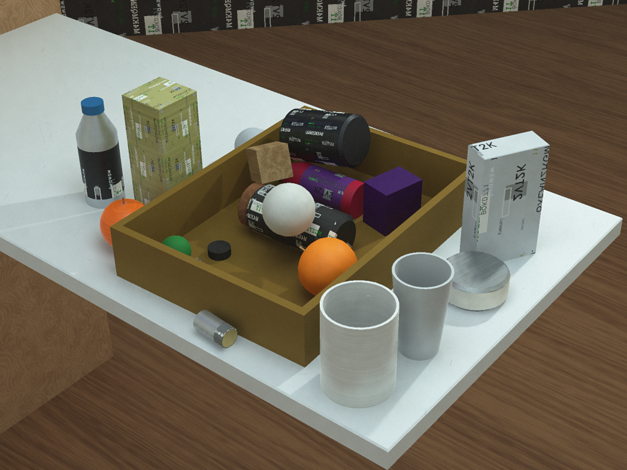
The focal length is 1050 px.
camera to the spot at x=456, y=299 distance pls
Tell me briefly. The spot at x=456, y=299 is at a depth of 127.4 cm.
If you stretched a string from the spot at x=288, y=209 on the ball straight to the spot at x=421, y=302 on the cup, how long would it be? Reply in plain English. Straight-line distance, the spot at x=288, y=209 on the ball to the spot at x=421, y=302 on the cup: 22.3 cm.
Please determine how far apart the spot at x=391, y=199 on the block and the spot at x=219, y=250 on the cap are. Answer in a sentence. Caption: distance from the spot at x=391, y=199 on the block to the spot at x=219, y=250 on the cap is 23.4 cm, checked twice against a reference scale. The vector from the spot at x=391, y=199 on the block to the spot at x=219, y=250 on the cap has a length of 23.4 cm.
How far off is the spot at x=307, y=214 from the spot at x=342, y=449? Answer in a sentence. In the real scene, the spot at x=342, y=449 and the spot at x=307, y=214 are separated by 113.5 cm, point to point.
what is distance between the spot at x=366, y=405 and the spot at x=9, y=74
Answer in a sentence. The direct distance between the spot at x=366, y=405 and the spot at x=9, y=74 works out to 102.3 cm.
